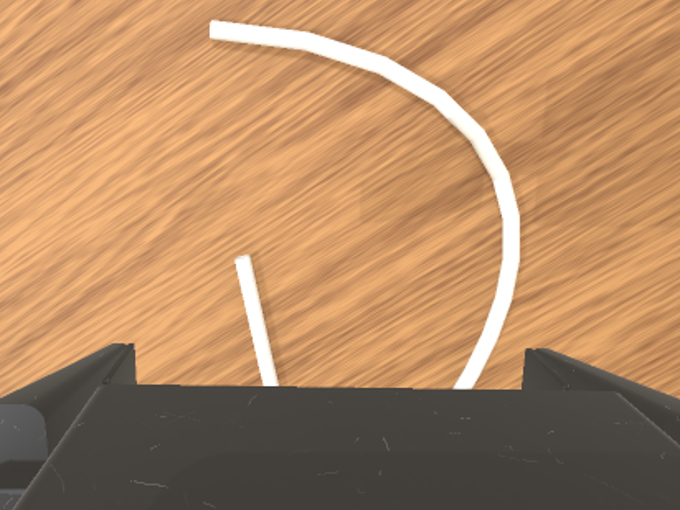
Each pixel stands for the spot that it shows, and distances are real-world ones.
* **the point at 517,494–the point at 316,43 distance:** 0.188 m
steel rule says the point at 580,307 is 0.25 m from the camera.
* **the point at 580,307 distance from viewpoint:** 0.25 m
